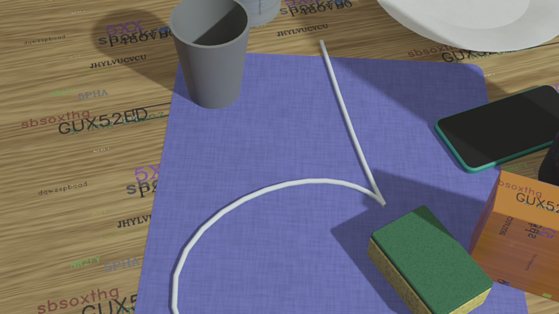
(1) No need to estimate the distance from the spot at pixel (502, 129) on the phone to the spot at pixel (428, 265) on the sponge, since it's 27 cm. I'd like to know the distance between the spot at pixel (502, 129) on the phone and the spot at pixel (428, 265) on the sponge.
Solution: 27 cm.
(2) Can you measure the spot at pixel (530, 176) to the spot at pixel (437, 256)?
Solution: 21.8 cm.
